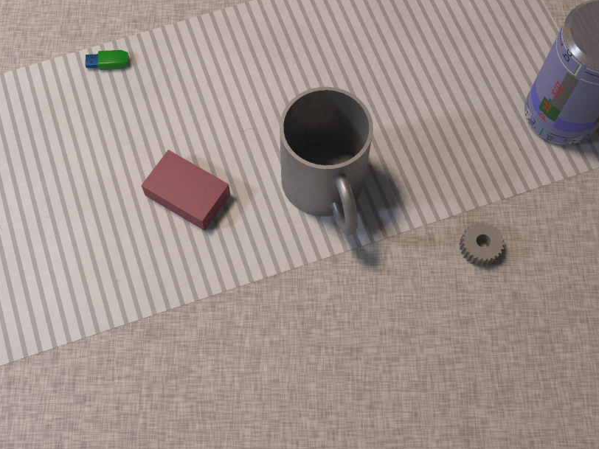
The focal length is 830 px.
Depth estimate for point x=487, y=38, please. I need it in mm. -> 769mm
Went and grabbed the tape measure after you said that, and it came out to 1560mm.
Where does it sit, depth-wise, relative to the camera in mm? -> 1560mm
